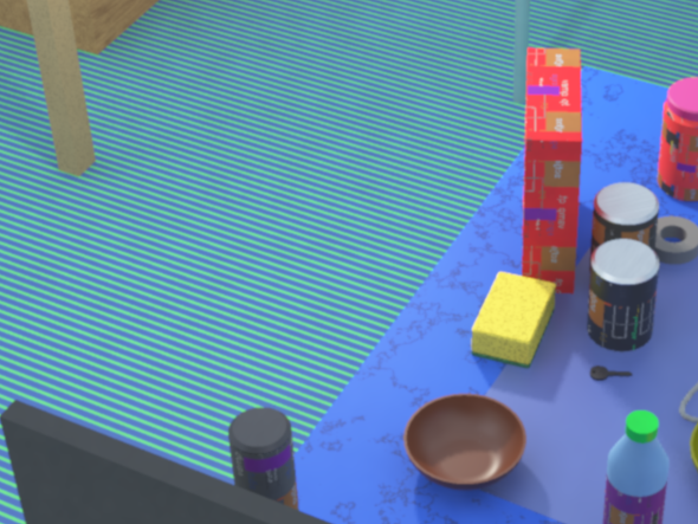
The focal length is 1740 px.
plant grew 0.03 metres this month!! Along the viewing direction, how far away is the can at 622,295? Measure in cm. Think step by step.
Physical span ≈ 7.2 cm
Endpoints: (590, 293), (656, 297)
Apparent span = sqrt((656 - 590)^2 + (297 - 293)^2) = 66 px
Distance = focal length * physical span / apparent span = 1740 * 7.2 / 66 = 189.8 cm
